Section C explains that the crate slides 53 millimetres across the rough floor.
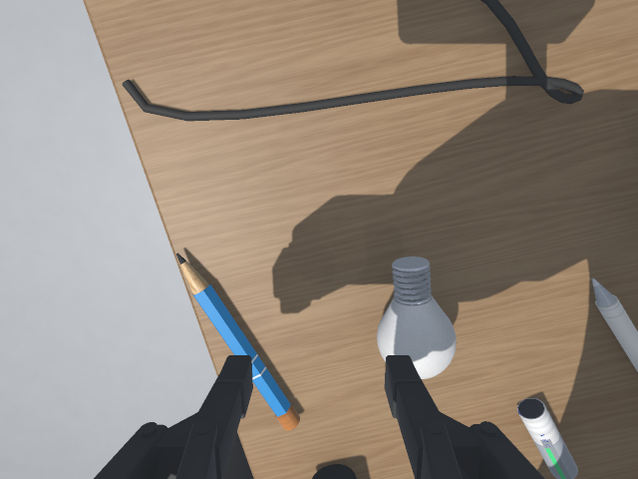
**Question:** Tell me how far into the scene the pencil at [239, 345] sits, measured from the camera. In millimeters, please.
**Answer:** 181 millimetres

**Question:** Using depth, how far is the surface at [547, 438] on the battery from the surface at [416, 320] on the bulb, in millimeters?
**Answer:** 115 millimetres

